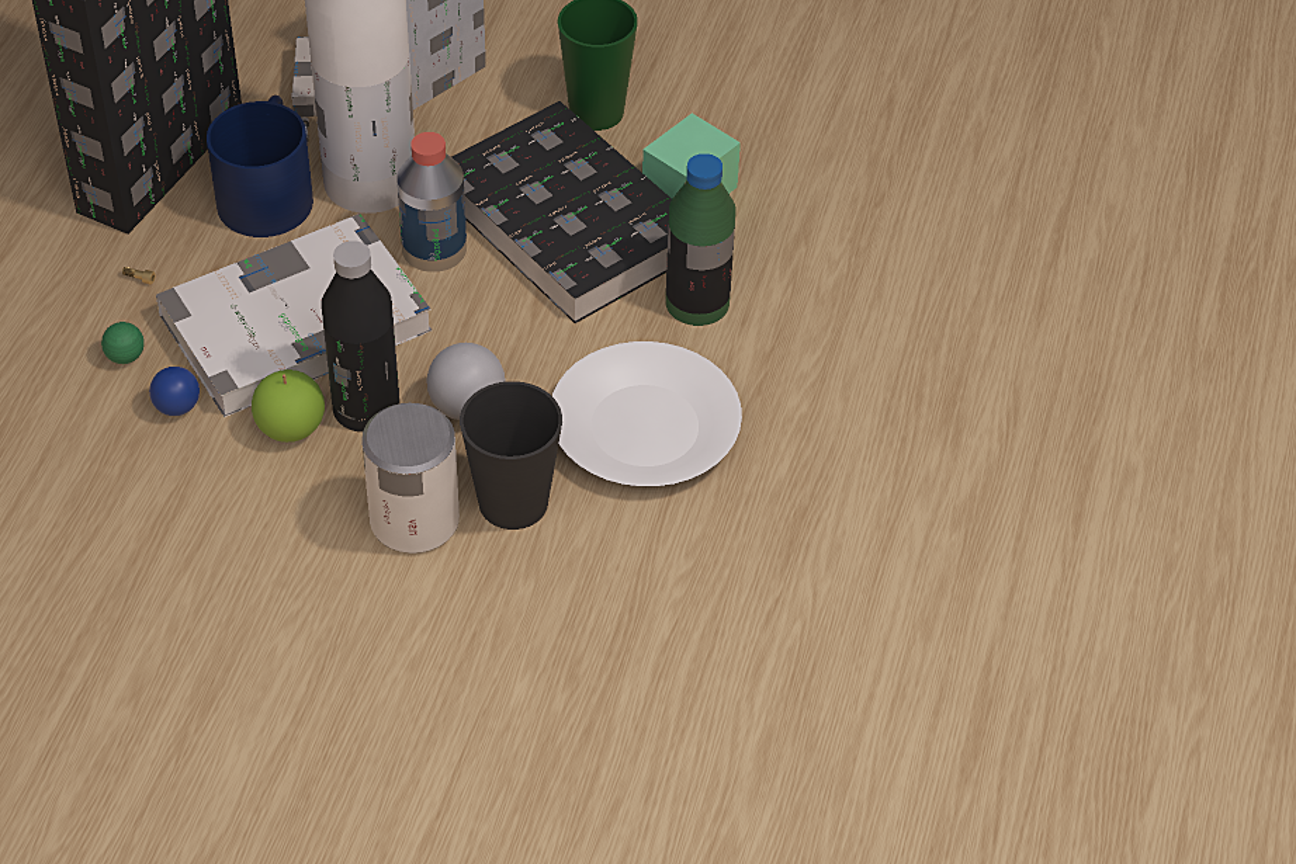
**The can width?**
Roughly 0.07 m.

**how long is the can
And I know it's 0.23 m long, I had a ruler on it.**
0.23 m.

